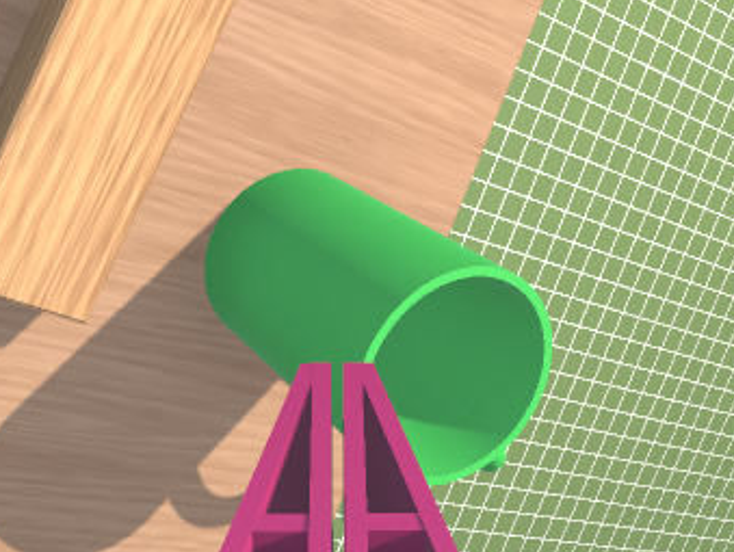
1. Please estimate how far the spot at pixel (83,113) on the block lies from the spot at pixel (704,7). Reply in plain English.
The spot at pixel (83,113) on the block and the spot at pixel (704,7) are 161.6 cm apart.
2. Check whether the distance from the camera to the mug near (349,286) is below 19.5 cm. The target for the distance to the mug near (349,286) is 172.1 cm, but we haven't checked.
No
